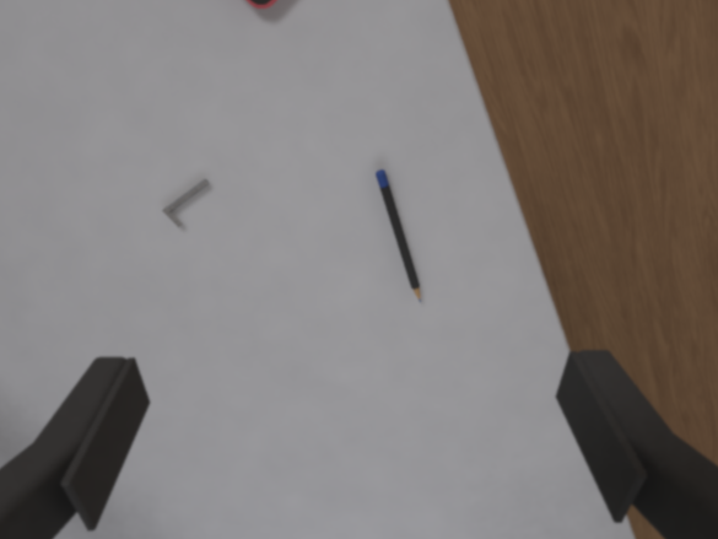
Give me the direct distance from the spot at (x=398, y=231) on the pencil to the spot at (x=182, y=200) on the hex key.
0.16 metres

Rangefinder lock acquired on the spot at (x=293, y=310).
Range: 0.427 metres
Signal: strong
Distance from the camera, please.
0.427 metres

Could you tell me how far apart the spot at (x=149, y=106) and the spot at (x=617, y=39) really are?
1.21 metres

